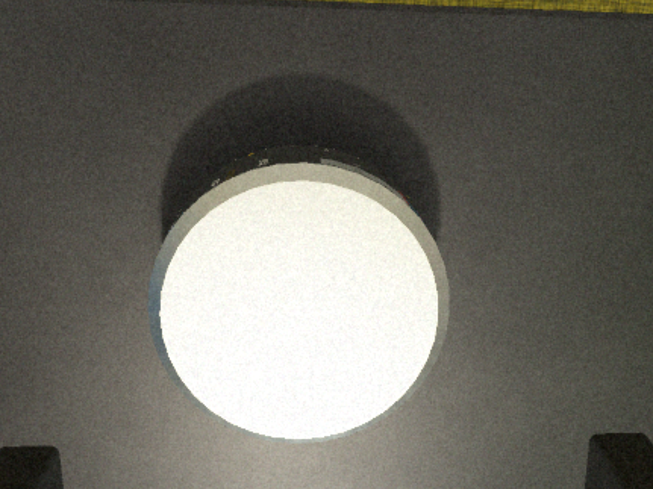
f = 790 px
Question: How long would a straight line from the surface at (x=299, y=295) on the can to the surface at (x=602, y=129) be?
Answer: about 0.109 meters

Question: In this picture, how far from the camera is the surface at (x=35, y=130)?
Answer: about 0.238 meters

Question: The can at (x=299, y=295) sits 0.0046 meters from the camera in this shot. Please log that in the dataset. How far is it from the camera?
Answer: 0.0046 meters can't be right. It looks like about 0.219 meters.

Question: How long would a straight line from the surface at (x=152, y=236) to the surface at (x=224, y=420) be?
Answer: about 0.061 meters

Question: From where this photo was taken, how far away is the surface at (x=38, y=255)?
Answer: about 0.249 meters

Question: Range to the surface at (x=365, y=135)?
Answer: about 0.241 meters

